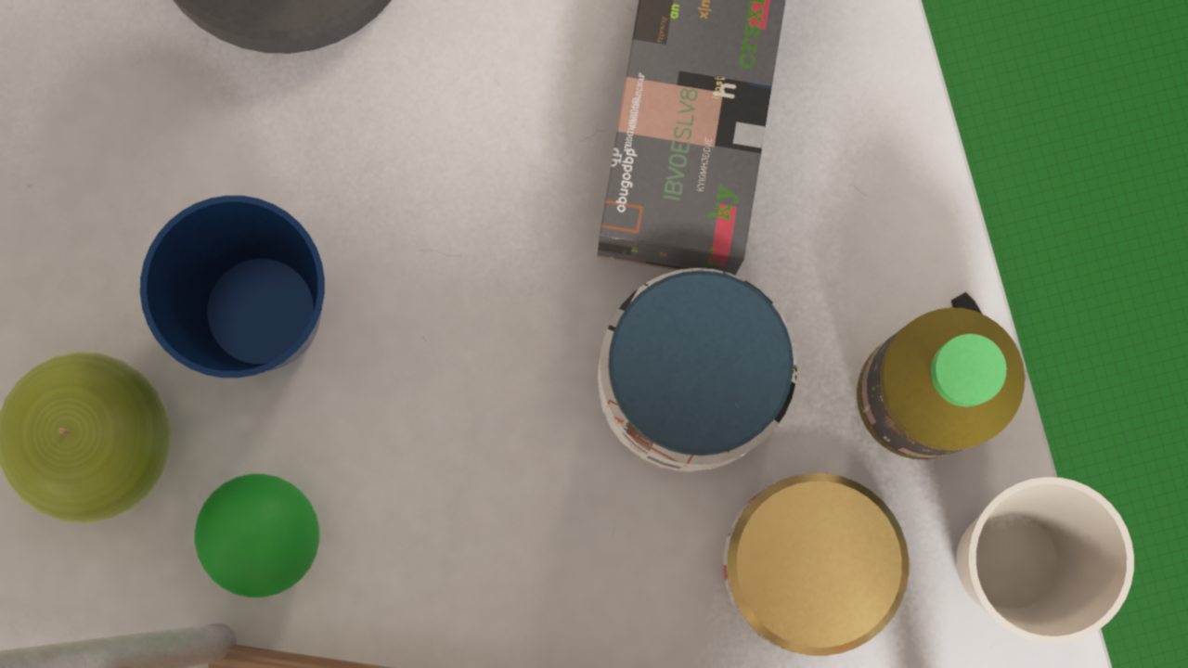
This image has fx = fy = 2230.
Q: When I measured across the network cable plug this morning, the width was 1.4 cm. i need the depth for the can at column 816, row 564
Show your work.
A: Physical size ≈ 8.6 cm
Edges: (723, 564), (908, 564)
Apparent size = 908 - 723 = 185 px
Distance = focal length * physical size / apparent size = 2230 * 8.6 / 185 = 103.7 cm
